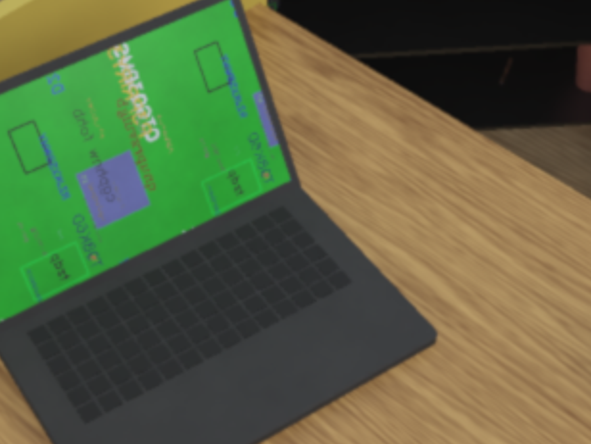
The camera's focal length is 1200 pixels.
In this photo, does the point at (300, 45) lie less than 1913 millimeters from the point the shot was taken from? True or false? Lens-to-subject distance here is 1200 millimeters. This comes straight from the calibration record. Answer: True
